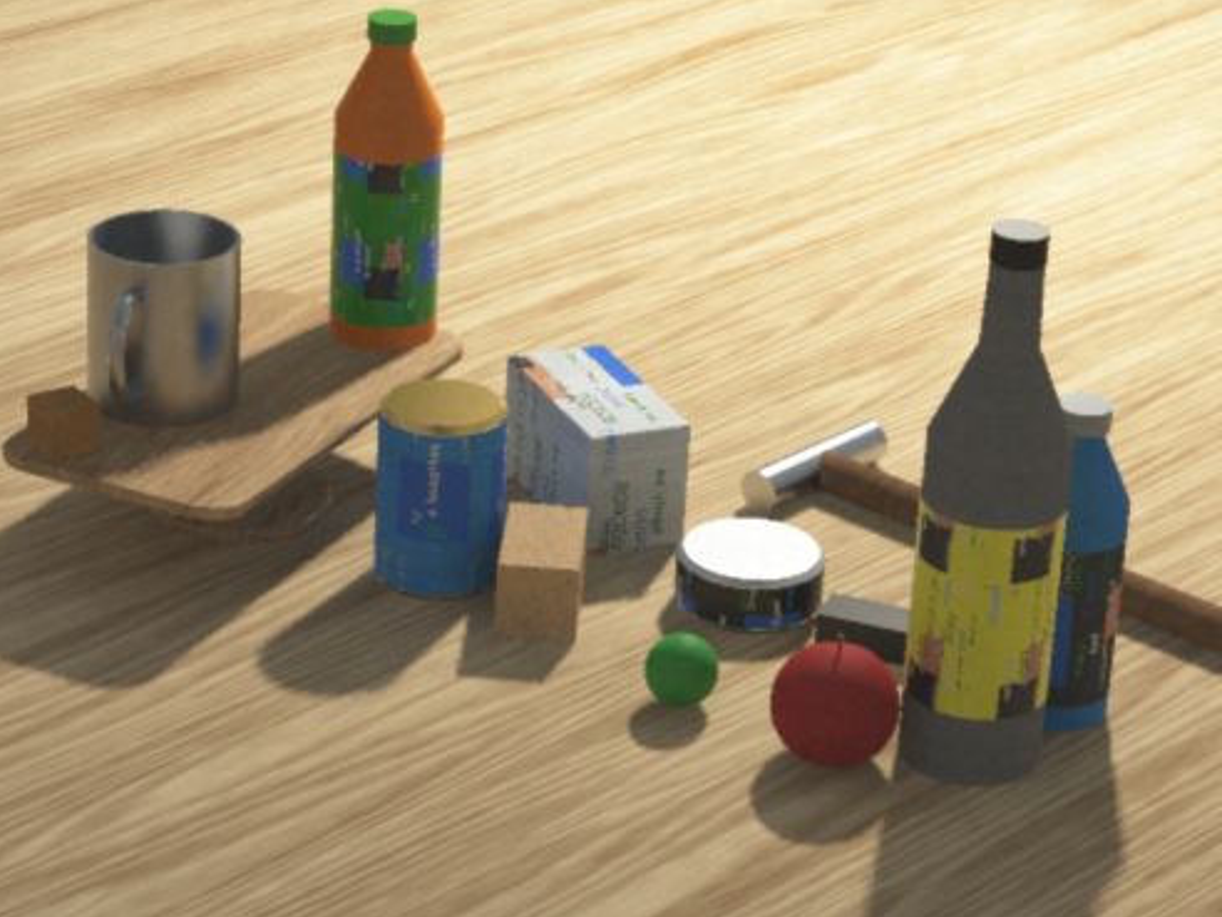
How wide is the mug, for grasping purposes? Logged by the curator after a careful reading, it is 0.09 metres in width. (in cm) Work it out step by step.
Actual size ≈ 9.0 cm (given)
So the width is 9.0 cm.
